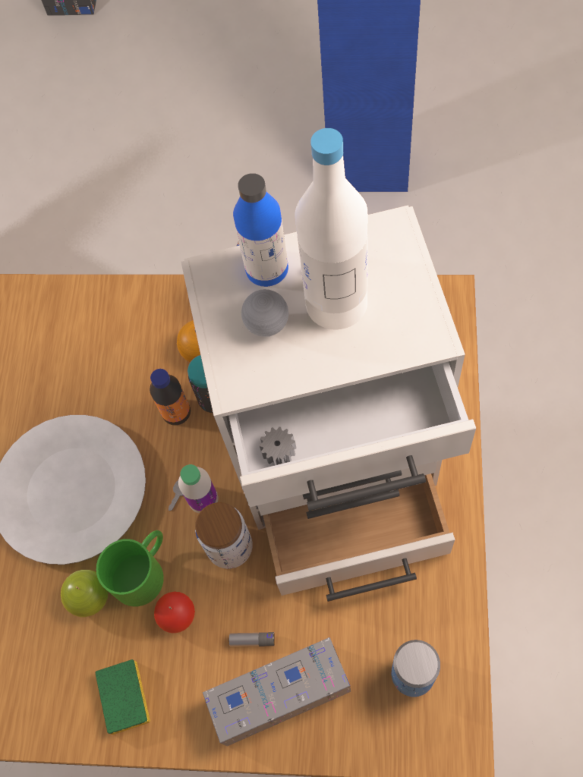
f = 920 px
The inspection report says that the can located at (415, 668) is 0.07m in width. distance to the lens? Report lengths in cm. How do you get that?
Physical size: about 7.0 cm, as given
Edges: (392, 663), (438, 673)
Apparent size = sqrt((438 - 392)^2 + (673 - 663)^2) = 47 px
Depth = focal length * physical size / apparent size = 920 * 7.0 / 47 = 137.0 cm
